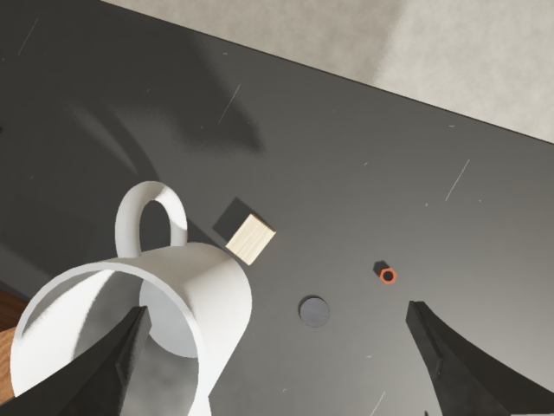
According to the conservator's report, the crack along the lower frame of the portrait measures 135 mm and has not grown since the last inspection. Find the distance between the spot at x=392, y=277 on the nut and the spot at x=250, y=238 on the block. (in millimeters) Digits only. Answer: 96
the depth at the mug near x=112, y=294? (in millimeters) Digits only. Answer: 203
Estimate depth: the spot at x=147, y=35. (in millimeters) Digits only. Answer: 248
